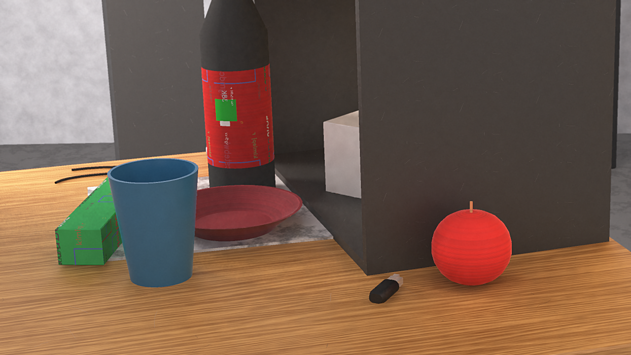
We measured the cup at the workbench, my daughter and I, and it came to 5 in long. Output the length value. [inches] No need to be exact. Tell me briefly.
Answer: You said it's 5 in.
